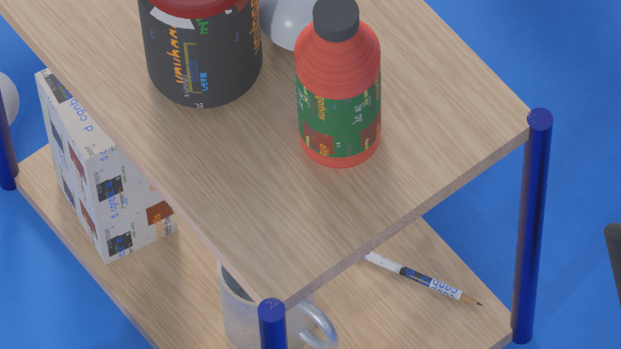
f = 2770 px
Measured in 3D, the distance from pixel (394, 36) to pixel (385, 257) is 0.31 metres.
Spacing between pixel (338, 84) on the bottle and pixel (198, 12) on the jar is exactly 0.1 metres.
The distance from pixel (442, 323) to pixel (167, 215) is 0.23 metres.
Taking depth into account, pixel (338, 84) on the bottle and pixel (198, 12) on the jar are 0.1 metres apart.
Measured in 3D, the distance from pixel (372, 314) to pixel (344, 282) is 0.03 metres.
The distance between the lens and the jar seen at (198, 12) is 1.75 metres.
